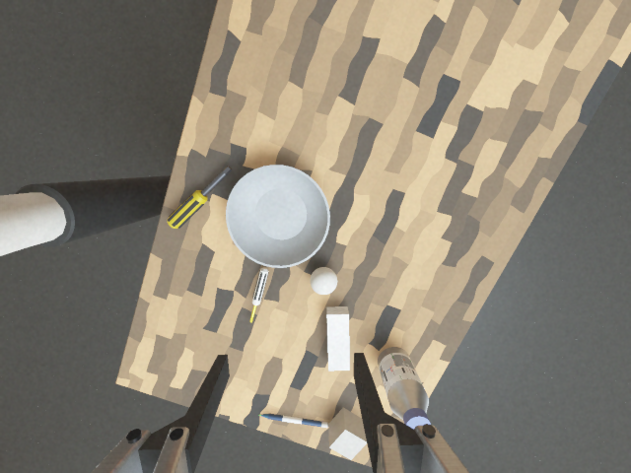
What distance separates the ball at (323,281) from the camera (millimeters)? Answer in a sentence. The camera is separated from the ball at (323,281) by 401 millimetres.
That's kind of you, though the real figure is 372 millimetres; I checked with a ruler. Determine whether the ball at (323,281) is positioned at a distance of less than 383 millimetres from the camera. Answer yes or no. Yes
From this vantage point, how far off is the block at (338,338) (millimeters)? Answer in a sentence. The block at (338,338) is at a depth of 405 millimetres.
